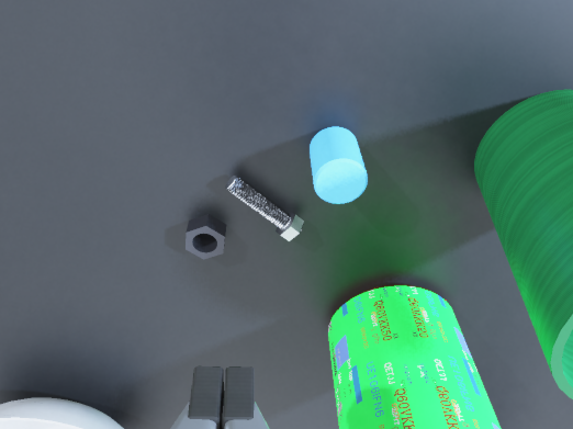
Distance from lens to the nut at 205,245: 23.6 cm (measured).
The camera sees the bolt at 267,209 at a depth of 21.8 cm.
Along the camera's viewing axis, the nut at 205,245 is 23.6 cm out.
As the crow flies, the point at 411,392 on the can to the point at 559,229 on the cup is 10 cm.
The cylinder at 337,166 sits 18 cm from the camera.
